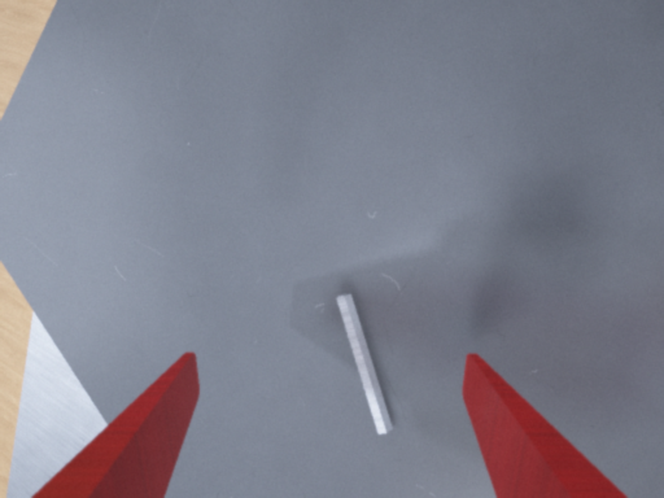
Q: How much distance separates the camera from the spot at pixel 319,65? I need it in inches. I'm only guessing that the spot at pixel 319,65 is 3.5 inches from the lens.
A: Depth: 5.5 inches.
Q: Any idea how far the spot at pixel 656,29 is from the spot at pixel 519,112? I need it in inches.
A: My estimate is 1.3 inches.
